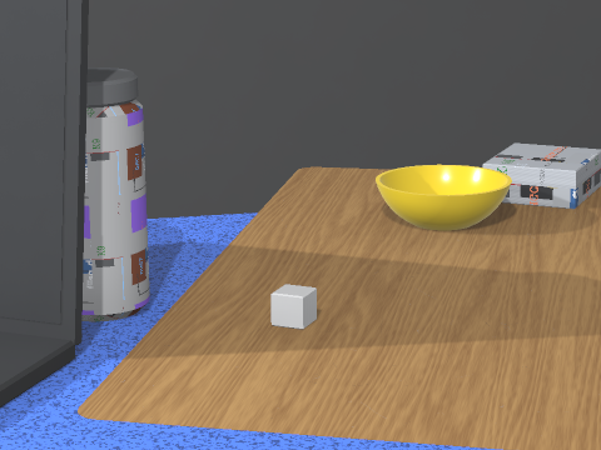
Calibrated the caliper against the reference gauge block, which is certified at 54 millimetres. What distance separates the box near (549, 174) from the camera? 1217 millimetres
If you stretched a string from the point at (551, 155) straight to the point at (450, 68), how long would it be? 314 millimetres
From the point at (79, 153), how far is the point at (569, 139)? 802 millimetres
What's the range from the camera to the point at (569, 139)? 1595 millimetres
